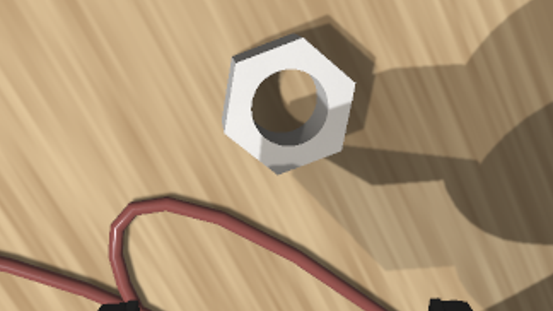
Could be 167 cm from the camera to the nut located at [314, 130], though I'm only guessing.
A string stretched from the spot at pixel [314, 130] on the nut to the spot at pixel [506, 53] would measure 7.6 cm.
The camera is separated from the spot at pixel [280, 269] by 25.1 cm.
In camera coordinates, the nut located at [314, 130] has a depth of 22.3 cm.
